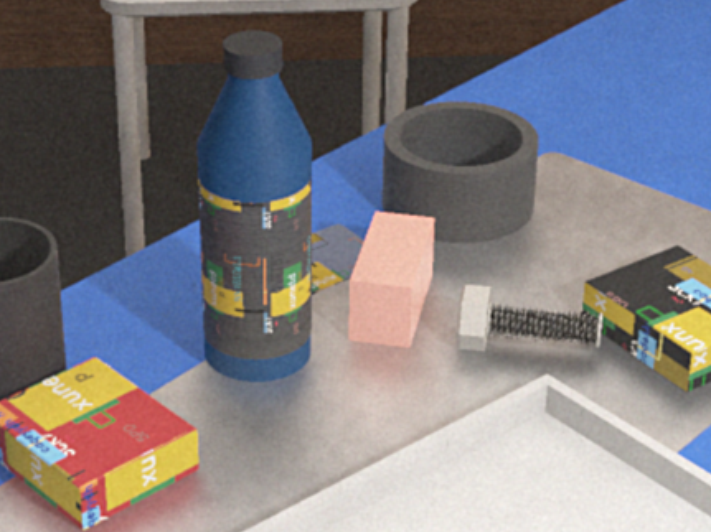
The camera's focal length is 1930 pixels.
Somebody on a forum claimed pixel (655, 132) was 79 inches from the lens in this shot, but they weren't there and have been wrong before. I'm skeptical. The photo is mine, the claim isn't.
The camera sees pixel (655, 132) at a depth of 51 inches.
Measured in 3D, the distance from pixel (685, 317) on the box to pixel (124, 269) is 13 inches.
